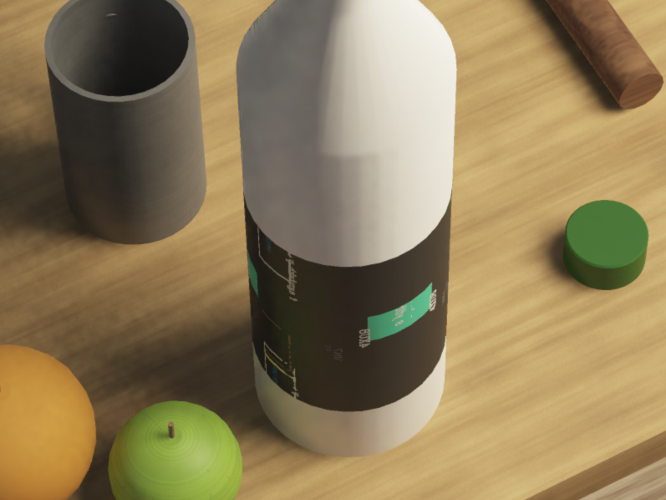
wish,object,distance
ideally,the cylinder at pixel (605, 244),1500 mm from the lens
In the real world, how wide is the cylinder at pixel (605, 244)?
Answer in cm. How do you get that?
Distance from the camera ≈ 137.9 cm
Endpoints: (564, 240), (646, 249)
Apparent size = √((646 − 564)² + (249 − 240)²) = 82 px
Focal length ≈ 2950 px
Physical size = distance from the camera × apparent size ÷ focal length = 137.9 × 82 ÷ 2950 = 3.8 cm
